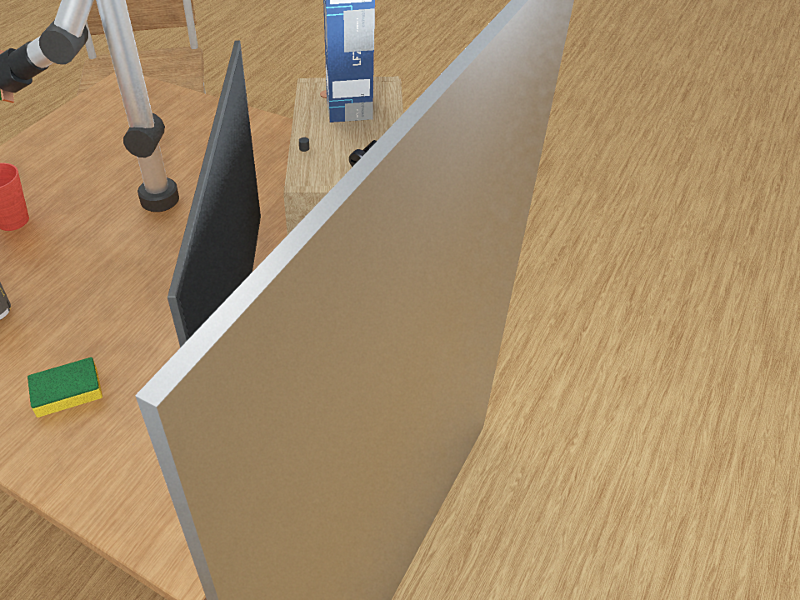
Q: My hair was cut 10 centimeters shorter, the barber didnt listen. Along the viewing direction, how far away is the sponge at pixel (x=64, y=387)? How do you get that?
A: True size ≈ 10.3 cm
Edges: (30, 397), (98, 377)
Size in pixels = √((98 - 30)² + (397 - 377)²) = 71 px
Focal length ≈ 730 px
Distance from the camera = focal length · true size / size in pixels = 730 · 10.3 / 71 = 105.9 cm
